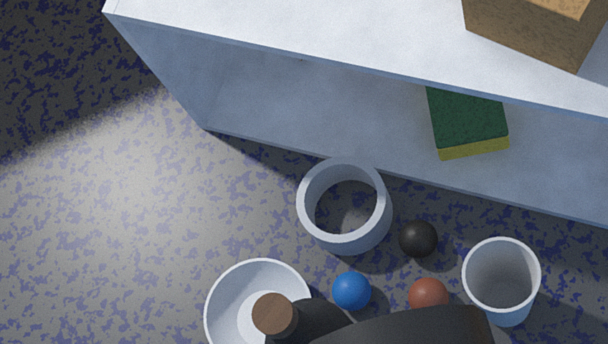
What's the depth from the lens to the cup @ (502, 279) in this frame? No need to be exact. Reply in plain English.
About 92 cm from the camera.
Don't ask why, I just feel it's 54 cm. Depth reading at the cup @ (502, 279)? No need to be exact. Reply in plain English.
Close to 92 cm.
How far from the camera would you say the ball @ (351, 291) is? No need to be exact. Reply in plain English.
92 cm.
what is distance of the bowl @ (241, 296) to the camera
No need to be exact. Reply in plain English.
About 98 cm.
